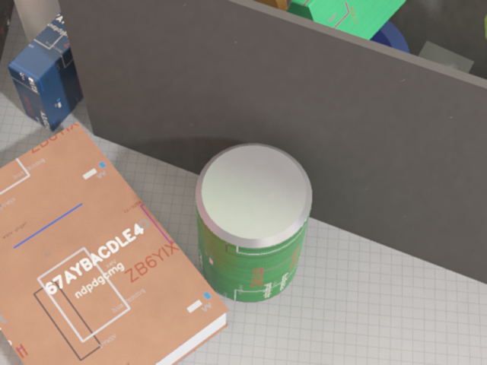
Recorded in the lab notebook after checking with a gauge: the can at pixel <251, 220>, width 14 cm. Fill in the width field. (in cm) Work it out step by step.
Physical span ≈ 14.0 cm (as stated)
There's nothing to calculate: the width is 14.0 cm.
